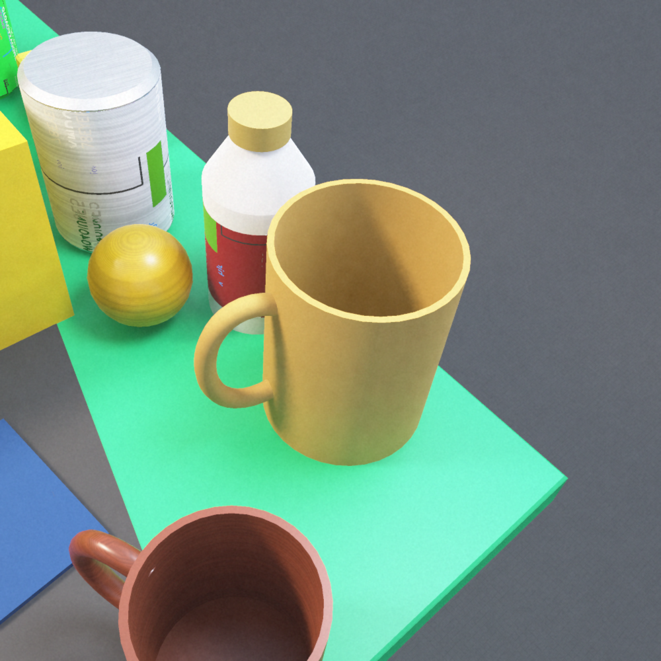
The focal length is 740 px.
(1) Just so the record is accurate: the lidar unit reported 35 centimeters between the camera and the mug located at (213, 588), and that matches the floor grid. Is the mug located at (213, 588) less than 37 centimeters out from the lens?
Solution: Yes
